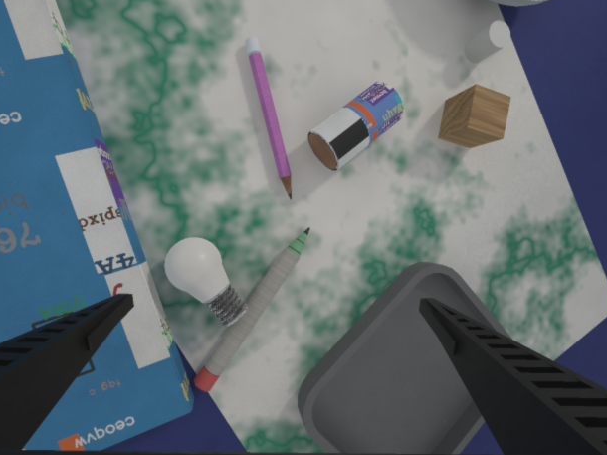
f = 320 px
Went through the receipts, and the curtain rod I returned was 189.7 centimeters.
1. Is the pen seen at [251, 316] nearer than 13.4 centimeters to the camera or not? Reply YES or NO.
NO
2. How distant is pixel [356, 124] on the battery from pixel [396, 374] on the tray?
approx. 15.6 centimeters
